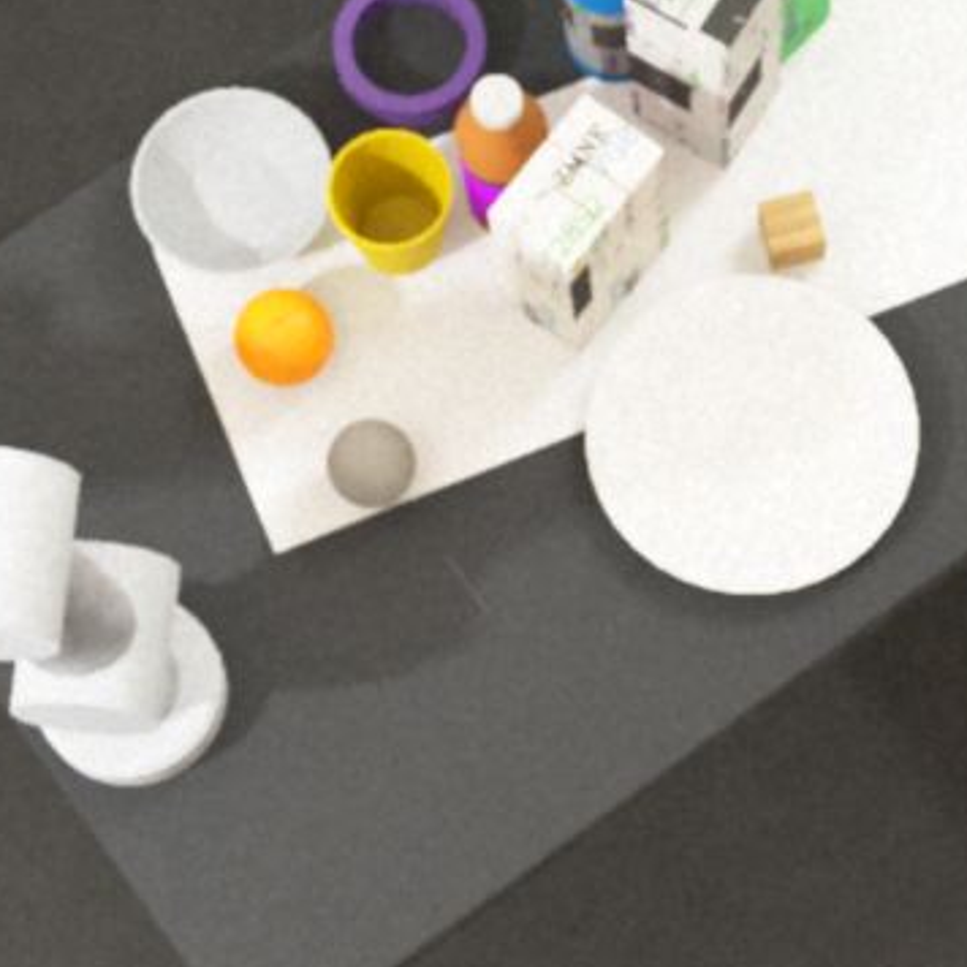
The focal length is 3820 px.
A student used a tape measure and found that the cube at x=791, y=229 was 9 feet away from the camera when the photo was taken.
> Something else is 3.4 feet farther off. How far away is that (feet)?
12.4 feet
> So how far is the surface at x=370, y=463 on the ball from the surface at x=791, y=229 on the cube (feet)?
1.1 feet
